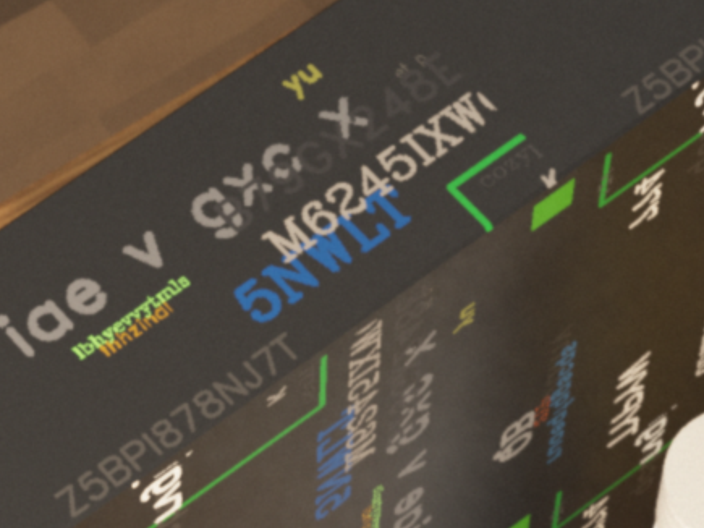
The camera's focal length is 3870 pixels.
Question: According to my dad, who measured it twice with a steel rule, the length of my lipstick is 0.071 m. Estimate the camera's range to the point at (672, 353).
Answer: 0.778 m

